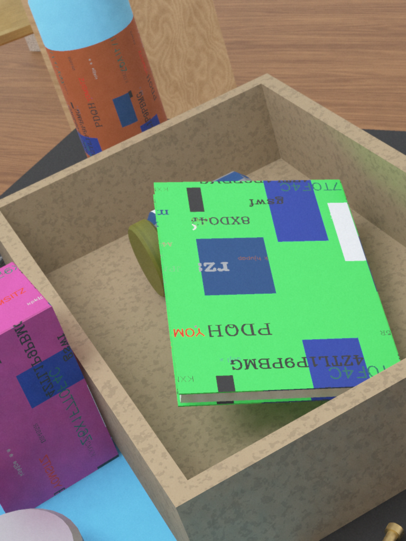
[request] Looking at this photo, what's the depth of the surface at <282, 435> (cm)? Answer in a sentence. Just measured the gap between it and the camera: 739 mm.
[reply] The range from the camera to the surface at <282, 435> is 73.9 cm.
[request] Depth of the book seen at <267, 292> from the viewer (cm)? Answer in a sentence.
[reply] The camera sees the book seen at <267, 292> at a depth of 92.1 cm.
